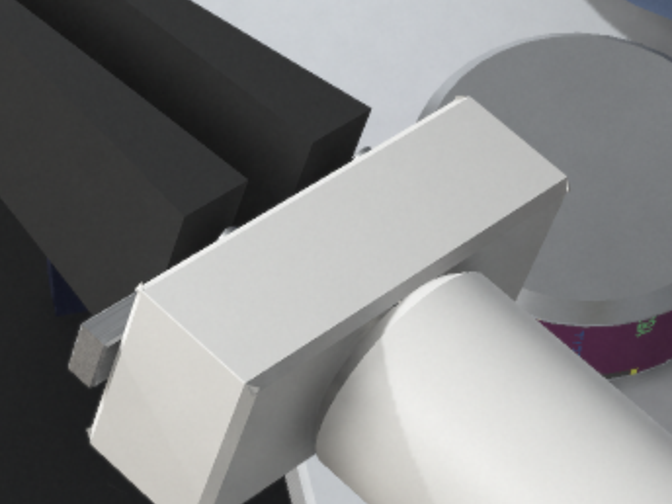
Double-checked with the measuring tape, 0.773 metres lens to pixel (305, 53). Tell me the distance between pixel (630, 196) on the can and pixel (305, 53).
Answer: ~0.104 metres
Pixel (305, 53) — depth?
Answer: 0.773 metres
